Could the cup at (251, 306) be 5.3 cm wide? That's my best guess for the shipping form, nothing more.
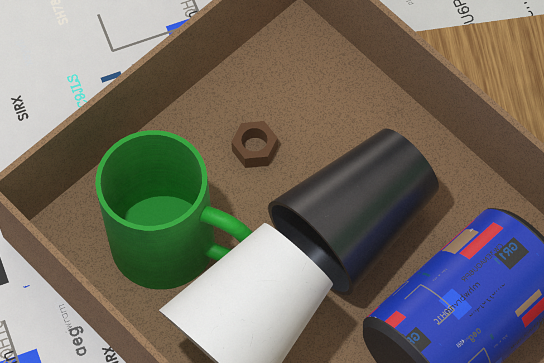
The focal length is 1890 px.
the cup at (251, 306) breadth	8.1 cm
